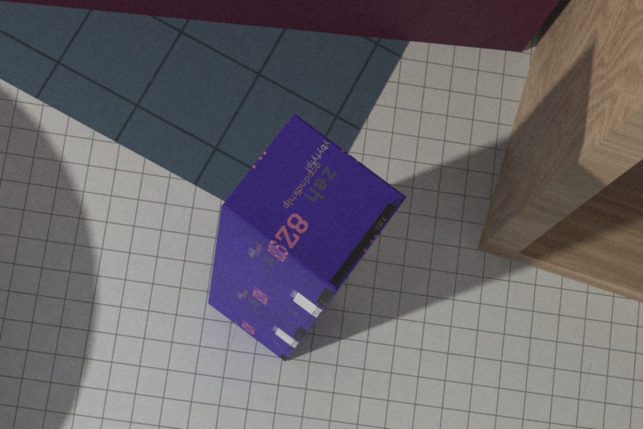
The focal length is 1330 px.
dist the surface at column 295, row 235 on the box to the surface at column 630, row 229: 0.25 m.
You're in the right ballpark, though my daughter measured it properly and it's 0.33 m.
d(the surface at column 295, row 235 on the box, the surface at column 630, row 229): 0.33 m.
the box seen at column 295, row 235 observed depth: 0.53 m.
